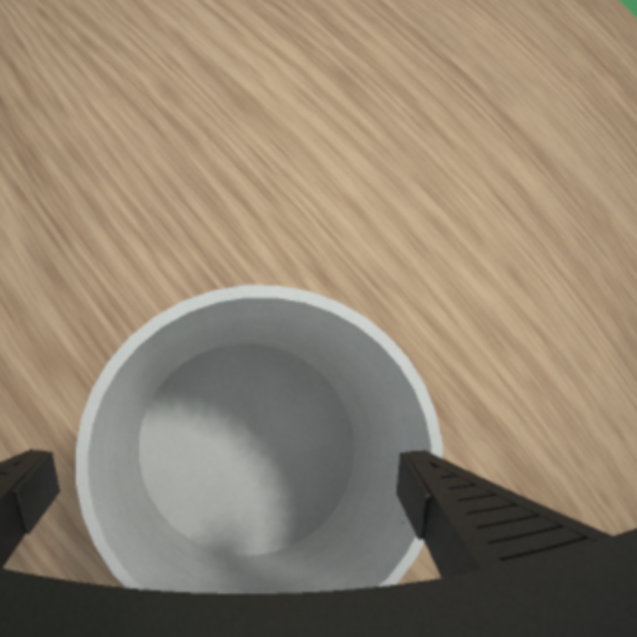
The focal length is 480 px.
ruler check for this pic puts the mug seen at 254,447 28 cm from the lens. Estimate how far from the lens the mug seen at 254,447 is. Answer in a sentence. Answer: It's 28 cm.
